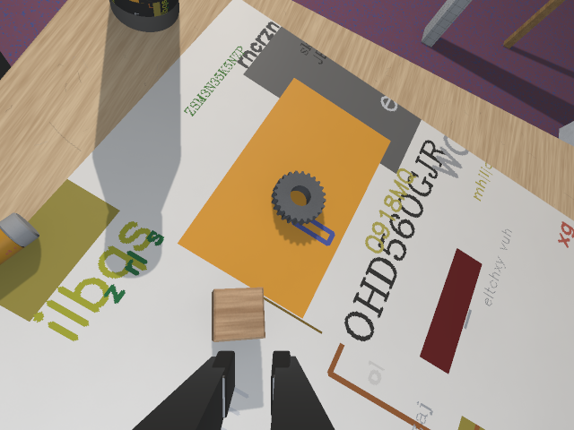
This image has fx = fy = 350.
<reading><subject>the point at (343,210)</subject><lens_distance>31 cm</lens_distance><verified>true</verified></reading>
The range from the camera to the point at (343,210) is 31 cm.
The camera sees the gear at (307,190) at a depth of 29.5 cm.
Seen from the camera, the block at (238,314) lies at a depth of 23 cm.
